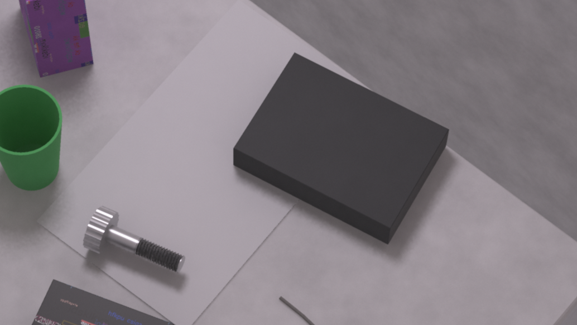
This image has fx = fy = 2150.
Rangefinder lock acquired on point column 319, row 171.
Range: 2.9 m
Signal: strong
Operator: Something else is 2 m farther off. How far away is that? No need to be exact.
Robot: That comes to 4.9 m.
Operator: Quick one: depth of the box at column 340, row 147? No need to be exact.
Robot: It's 2.9 m away.
